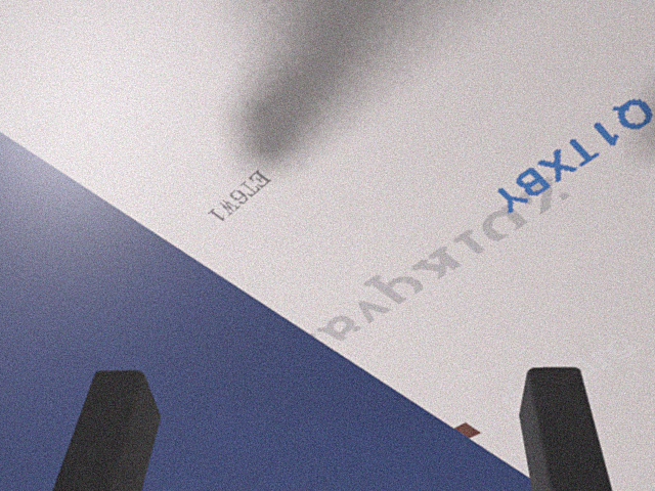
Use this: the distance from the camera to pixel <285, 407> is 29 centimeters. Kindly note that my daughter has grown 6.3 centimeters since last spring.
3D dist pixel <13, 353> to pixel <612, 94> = 22.5 centimeters
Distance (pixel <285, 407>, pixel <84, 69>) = 15.7 centimeters
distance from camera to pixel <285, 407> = 29 centimeters
